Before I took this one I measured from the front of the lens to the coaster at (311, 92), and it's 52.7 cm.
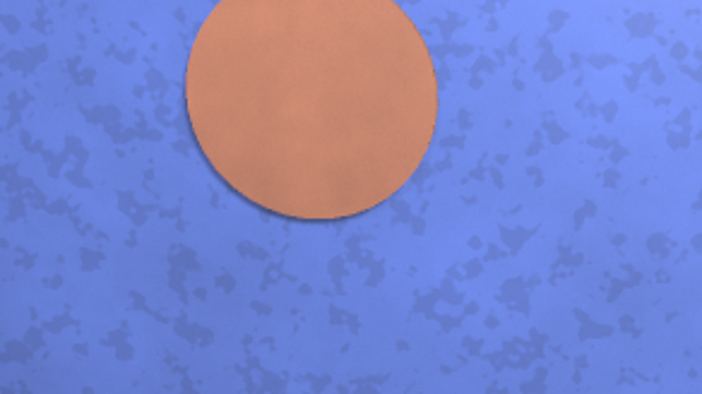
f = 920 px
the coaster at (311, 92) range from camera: 52.7 cm
